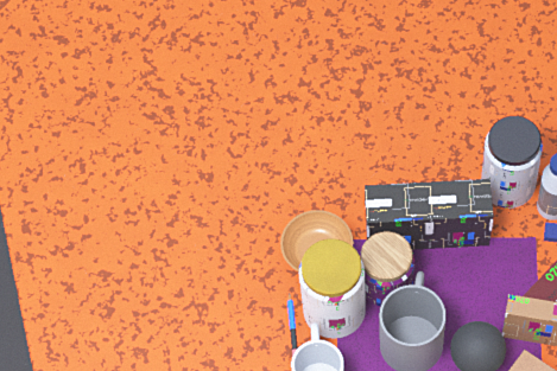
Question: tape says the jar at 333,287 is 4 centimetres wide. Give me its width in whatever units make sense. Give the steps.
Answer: Physical size ≈ 4.0 cm (from the question)
Answer: 4.0 cm
